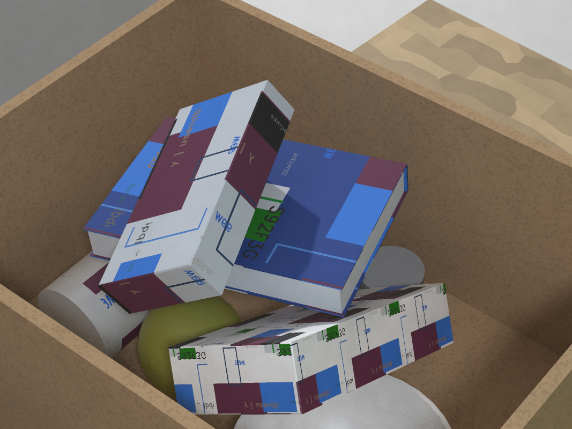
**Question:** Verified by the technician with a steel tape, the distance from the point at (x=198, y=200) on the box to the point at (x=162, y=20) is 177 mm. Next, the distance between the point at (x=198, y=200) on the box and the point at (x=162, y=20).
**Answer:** I get 177 mm.

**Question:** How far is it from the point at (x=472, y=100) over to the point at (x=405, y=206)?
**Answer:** It comes to 185 mm.

